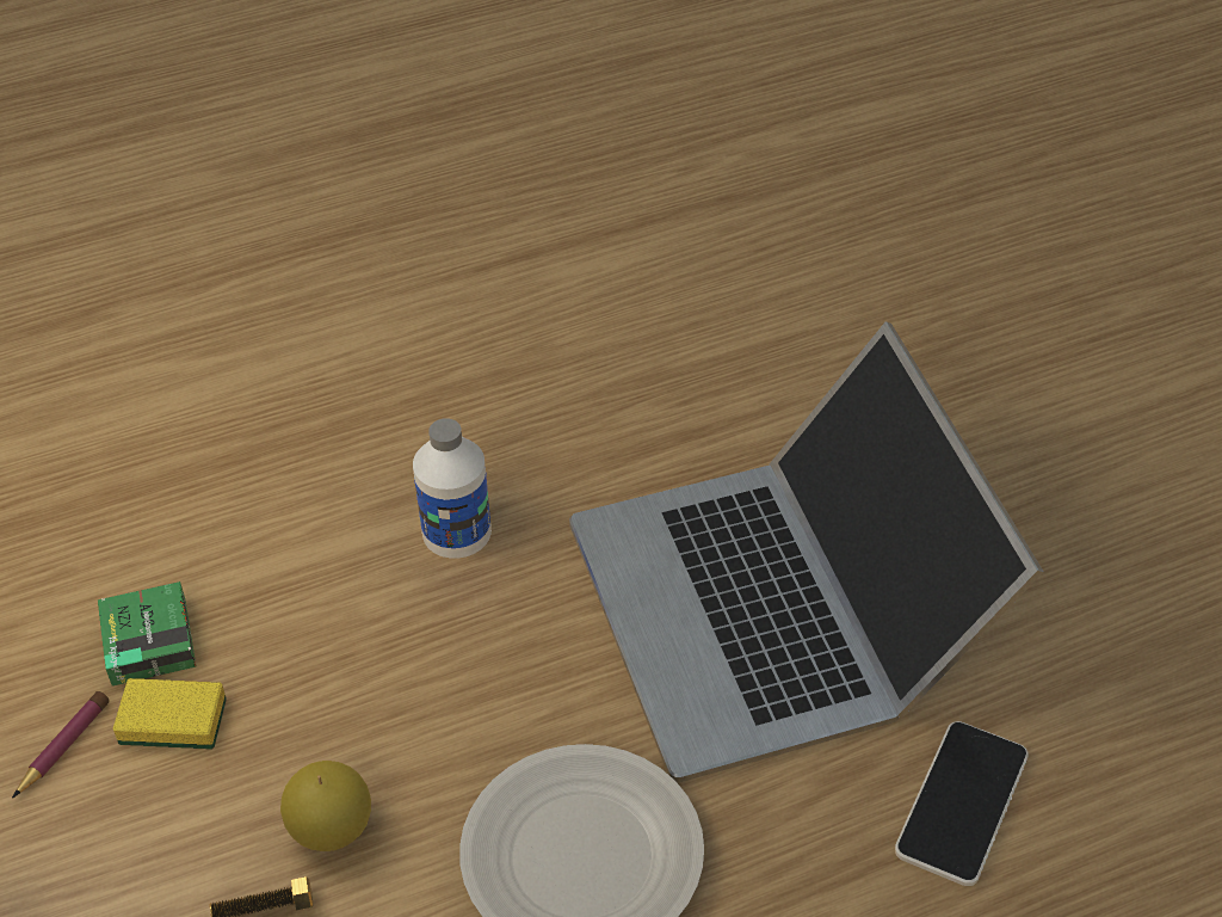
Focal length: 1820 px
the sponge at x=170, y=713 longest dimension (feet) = 0.3
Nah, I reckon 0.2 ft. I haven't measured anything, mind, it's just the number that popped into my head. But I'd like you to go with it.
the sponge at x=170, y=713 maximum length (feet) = 0.3
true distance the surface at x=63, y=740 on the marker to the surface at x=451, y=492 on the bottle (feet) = 1.3
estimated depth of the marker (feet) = 5.3
